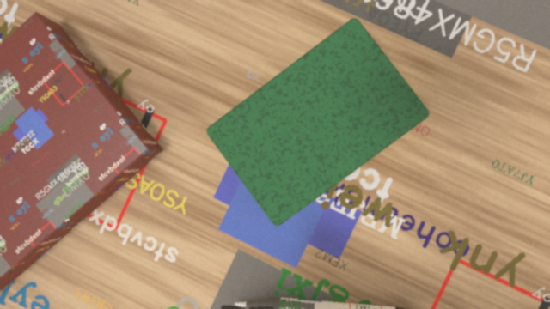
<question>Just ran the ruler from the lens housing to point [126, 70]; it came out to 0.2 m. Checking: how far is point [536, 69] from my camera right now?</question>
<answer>The depth is 0.185 m.</answer>
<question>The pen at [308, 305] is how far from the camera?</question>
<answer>0.185 m.</answer>
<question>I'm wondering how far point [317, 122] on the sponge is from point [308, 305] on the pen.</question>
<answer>It comes to 0.08 m.</answer>
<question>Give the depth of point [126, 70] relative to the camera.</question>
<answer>Based on your figure, 0.2 m.</answer>
